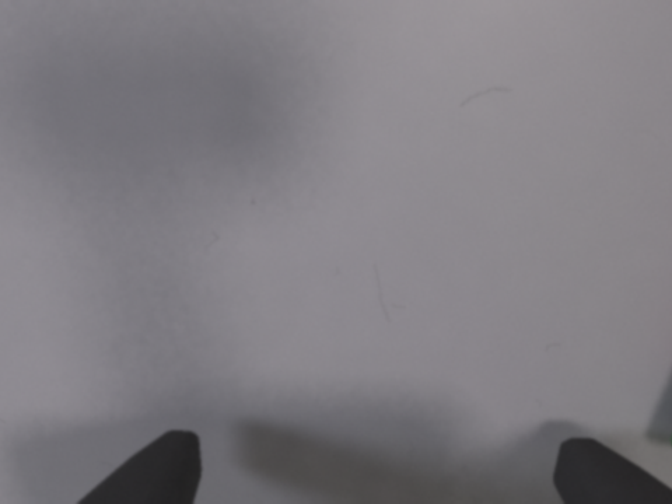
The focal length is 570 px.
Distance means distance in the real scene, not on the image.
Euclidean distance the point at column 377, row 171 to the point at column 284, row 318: 3 centimeters
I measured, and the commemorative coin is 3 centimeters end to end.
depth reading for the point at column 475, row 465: 13 centimeters
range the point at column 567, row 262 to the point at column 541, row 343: 2 centimeters
